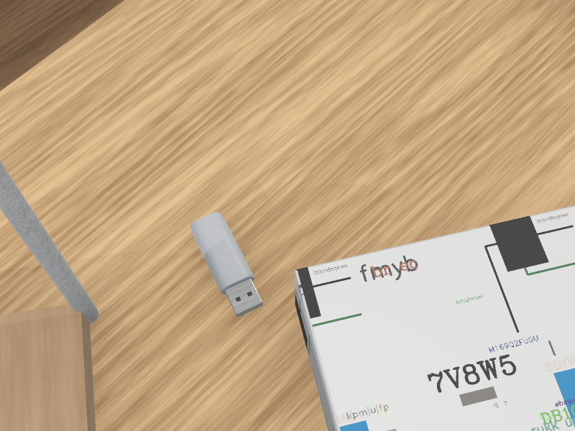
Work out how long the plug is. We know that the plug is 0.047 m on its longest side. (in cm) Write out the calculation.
Actual size ≈ 4.7 cm (as stated)
So the length is 4.7 cm.
